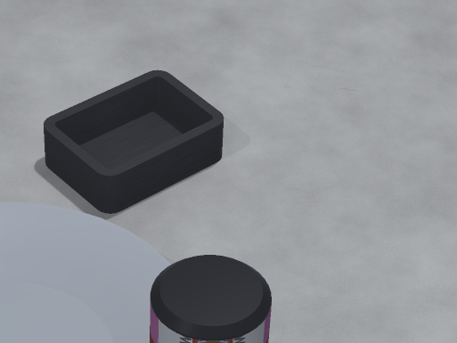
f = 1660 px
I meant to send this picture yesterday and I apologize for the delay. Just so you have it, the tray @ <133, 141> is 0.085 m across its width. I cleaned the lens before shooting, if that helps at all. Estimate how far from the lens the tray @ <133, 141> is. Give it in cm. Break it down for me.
Physical size: about 8.5 cm, as given
Edge pixels: (59, 177), (208, 102)
Apparent size = sqrt((208 - 59)^2 + (177 - 102)^2) = 167 px
Distance = focal length * physical size / apparent size = 1660 * 8.5 / 167 = 84.5 cm
